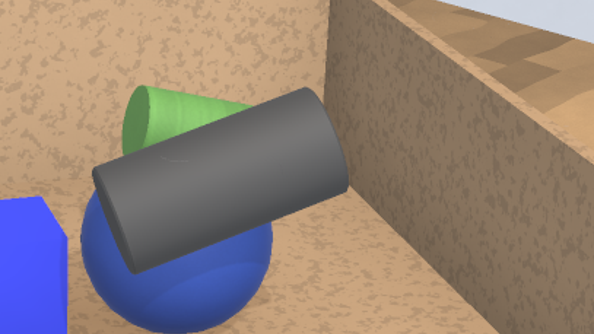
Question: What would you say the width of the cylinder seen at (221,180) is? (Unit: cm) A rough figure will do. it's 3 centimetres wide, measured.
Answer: 3 centimetres

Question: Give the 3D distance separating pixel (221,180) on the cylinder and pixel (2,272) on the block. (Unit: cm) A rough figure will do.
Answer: ~8 centimetres

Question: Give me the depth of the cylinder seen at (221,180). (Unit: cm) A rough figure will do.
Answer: ~48 centimetres

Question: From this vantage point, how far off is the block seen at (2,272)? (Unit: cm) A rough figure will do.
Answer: ~52 centimetres

